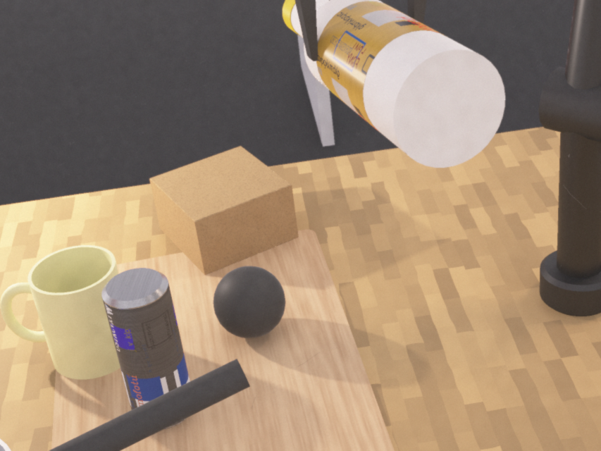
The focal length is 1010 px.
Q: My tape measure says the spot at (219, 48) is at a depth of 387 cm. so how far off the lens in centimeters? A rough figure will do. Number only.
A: 387
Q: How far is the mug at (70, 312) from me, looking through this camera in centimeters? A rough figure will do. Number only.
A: 88
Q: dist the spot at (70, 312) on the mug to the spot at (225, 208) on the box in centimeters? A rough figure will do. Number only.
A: 21
